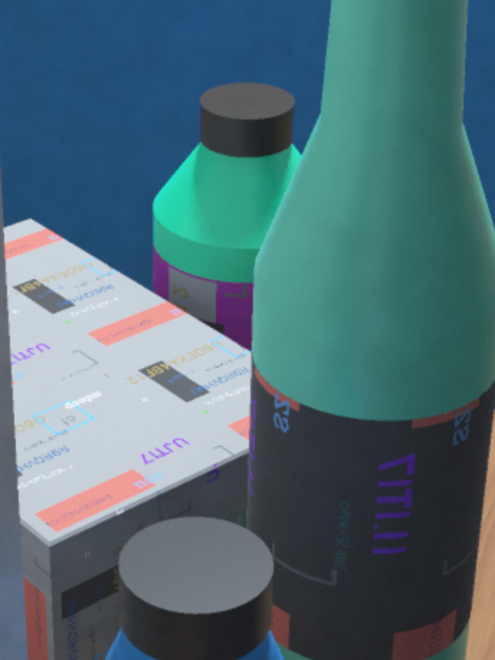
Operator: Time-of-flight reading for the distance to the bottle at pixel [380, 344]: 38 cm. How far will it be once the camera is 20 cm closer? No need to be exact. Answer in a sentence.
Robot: That comes to 18 cm.
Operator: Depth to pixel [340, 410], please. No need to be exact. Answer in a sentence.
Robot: The depth is 39 cm.
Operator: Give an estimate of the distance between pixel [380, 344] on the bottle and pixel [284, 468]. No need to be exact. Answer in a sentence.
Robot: It comes to 5 cm.
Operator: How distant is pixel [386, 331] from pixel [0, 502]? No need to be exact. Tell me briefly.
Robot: 10 cm
